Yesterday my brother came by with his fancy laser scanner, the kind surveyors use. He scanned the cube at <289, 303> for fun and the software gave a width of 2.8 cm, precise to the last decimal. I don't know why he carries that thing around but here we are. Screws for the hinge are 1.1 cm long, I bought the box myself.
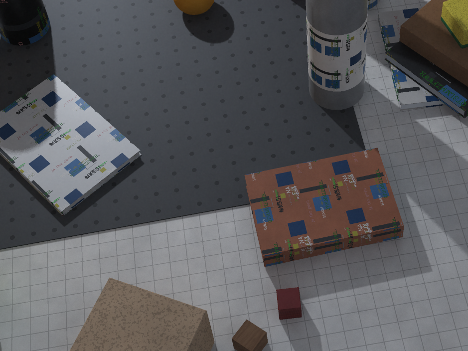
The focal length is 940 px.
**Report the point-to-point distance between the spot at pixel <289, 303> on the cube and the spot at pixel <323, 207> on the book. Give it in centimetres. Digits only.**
14.2

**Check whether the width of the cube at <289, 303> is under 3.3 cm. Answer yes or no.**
Yes.

